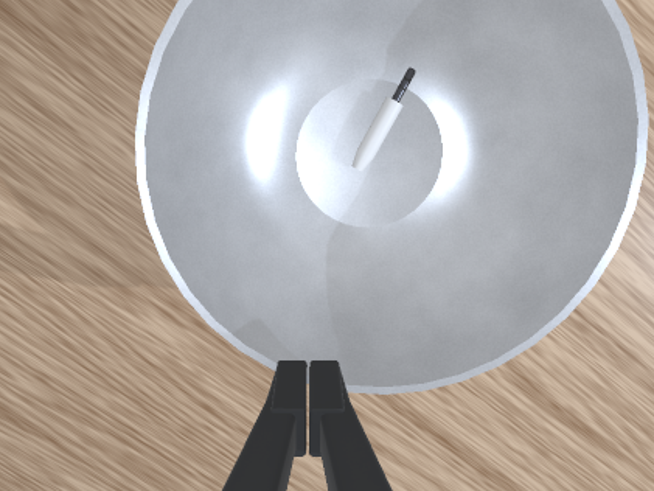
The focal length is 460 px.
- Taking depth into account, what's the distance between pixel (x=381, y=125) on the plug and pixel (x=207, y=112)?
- 6.9 centimeters
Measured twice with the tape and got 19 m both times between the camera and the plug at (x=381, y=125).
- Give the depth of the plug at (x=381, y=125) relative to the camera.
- I think there's been a mix-up: it looks like 18.6 centimeters, not 19 m.
